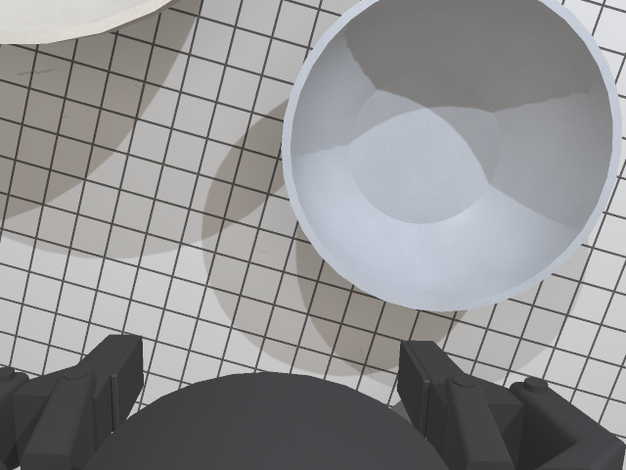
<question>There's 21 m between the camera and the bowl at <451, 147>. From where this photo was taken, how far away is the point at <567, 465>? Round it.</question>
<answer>9 cm</answer>
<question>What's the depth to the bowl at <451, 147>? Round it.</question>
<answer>It looks closer to 21 cm, so I'd double-check that 21 m.</answer>
